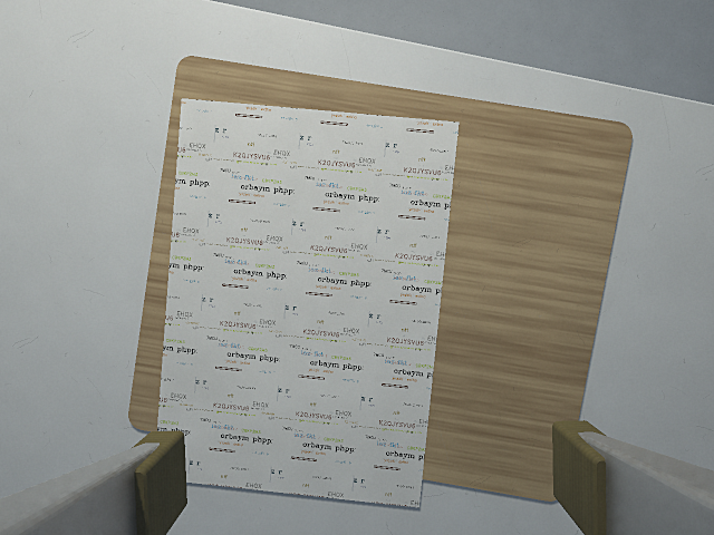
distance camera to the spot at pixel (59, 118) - 37.4 centimeters
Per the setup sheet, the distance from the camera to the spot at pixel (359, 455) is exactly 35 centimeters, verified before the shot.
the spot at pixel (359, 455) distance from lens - 35 centimeters
